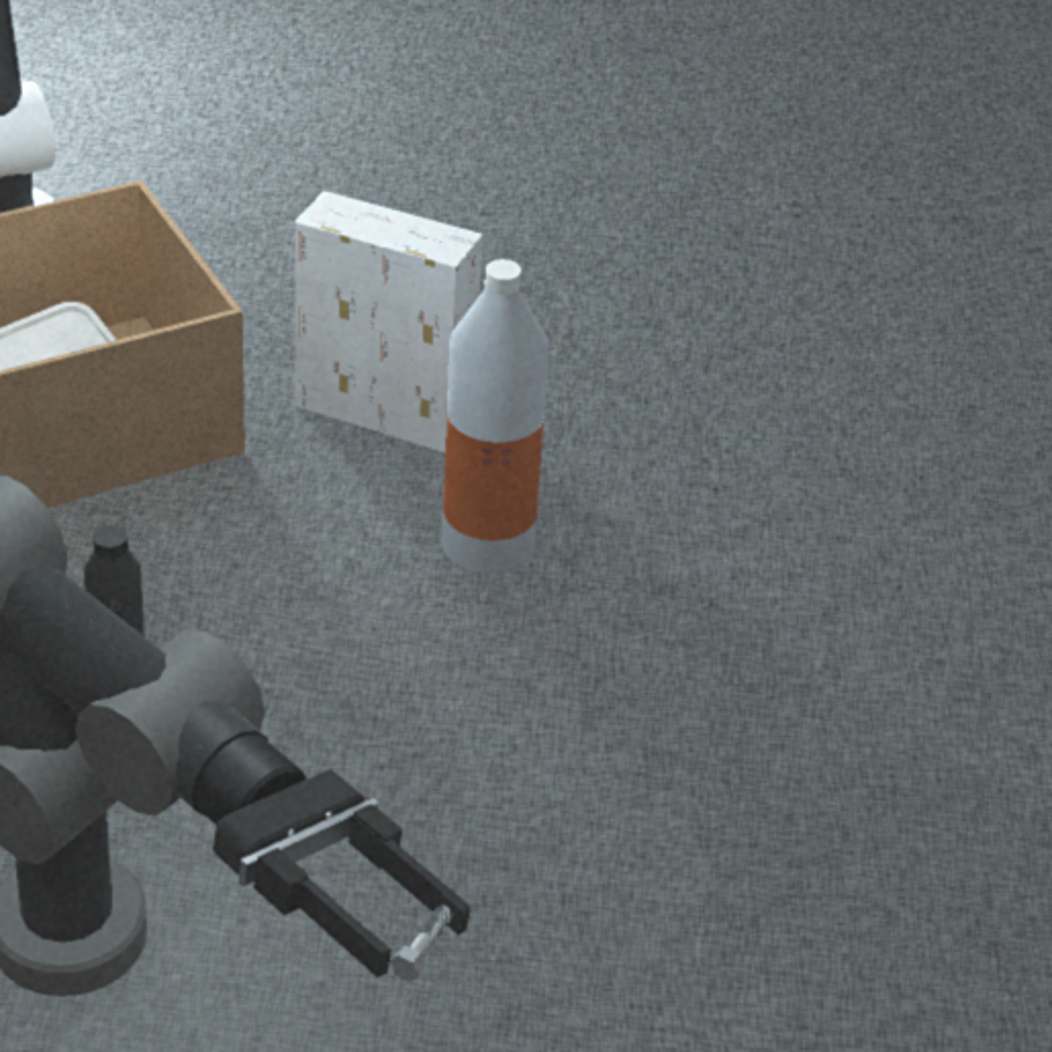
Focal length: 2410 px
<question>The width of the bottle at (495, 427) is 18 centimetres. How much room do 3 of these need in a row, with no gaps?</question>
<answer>54 centimetres</answer>
